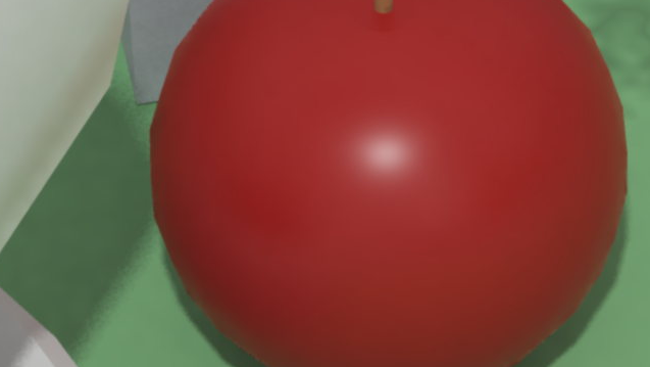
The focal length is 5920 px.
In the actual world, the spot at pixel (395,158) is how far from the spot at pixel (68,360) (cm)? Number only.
5.1
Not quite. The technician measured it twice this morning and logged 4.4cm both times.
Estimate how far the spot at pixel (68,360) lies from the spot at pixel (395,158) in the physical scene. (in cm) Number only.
4.4
